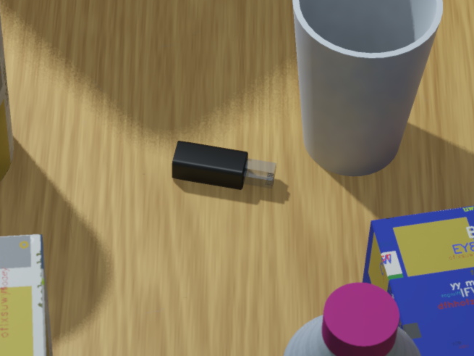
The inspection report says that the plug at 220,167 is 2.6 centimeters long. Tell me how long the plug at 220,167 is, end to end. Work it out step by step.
Actual size = 2.6 cm (as stated)
No estimate is needed, so the answer is 2.6 cm.
